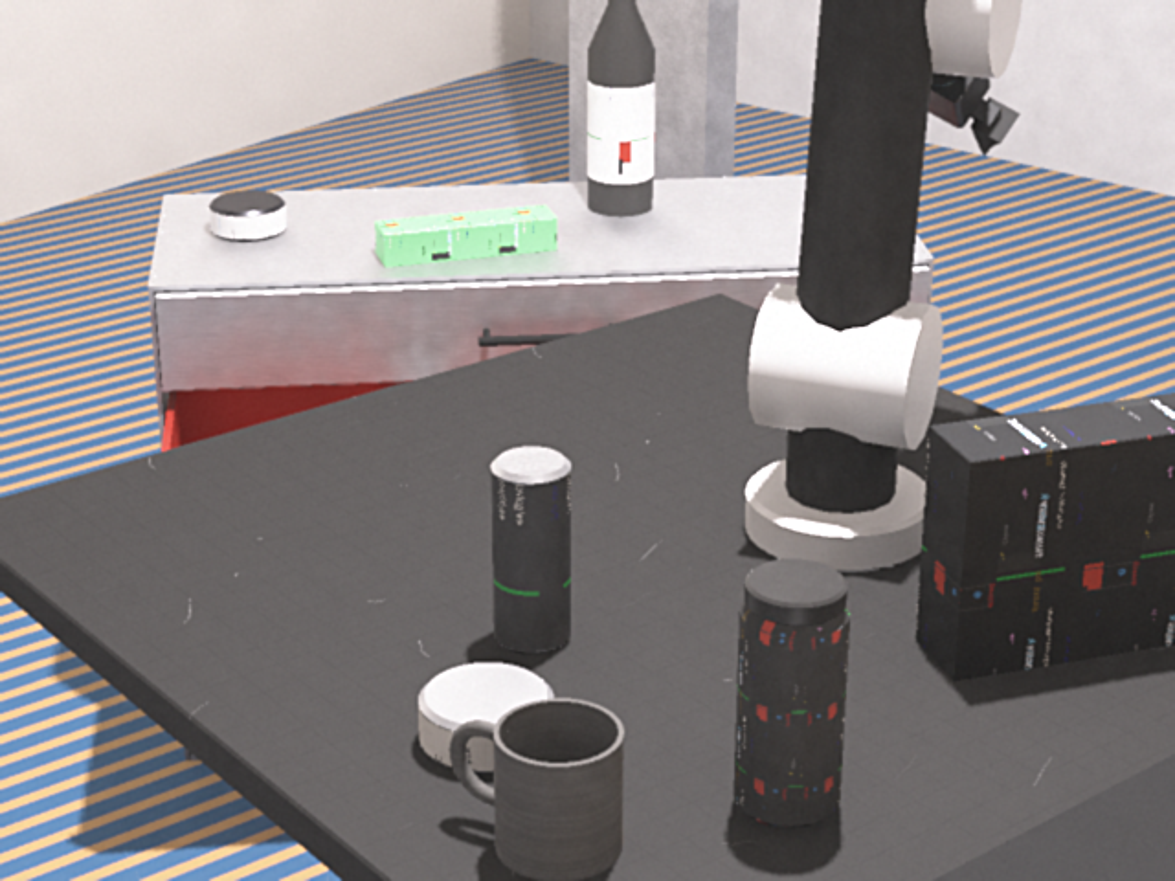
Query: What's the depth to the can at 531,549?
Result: That's 1.56 meters.
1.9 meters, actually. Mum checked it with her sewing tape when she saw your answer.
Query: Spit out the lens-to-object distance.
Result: No need to estimate: it's 1.9 meters.
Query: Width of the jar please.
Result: 0.08 meters
